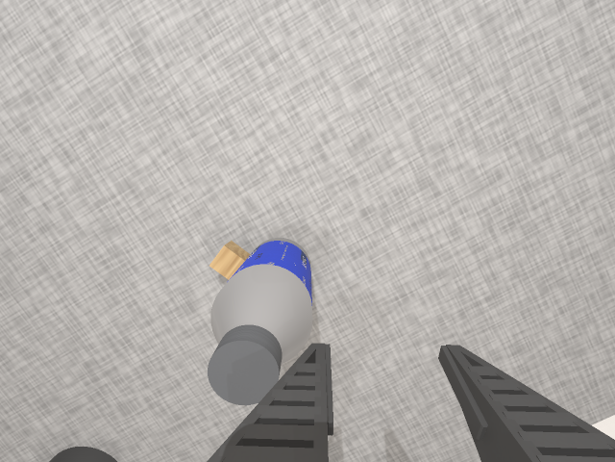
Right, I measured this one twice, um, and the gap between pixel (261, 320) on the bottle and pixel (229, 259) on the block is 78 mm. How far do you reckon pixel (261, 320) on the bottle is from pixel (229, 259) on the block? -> 78 mm
